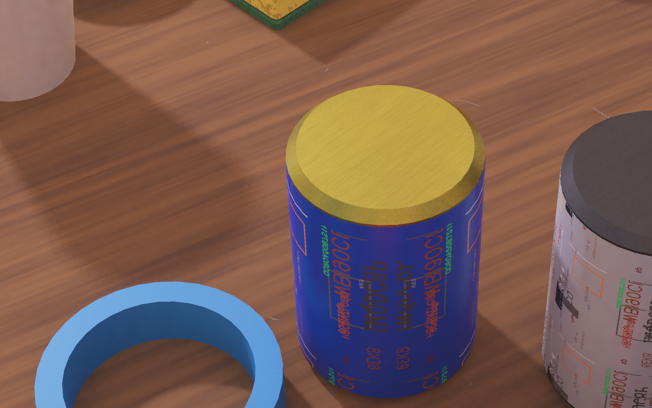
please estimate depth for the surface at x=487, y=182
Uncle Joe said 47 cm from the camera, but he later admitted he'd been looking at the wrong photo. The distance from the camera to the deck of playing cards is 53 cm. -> 72.3 cm
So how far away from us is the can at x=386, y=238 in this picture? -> 56.6 cm
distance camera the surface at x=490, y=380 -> 64.4 cm
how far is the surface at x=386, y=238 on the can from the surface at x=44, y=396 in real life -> 15.4 cm
